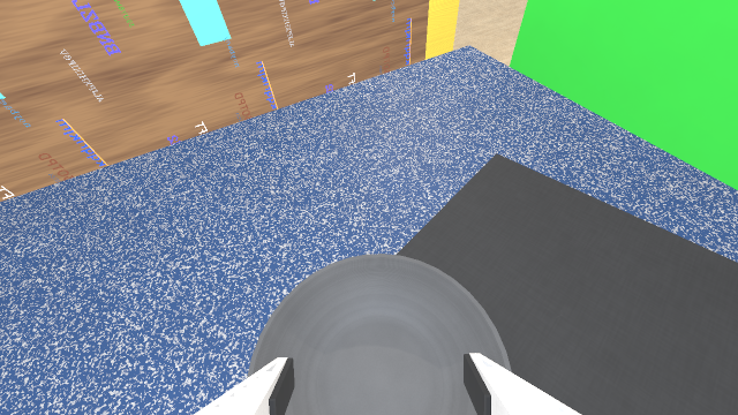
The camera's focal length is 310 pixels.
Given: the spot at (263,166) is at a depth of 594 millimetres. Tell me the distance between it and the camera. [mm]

594mm.

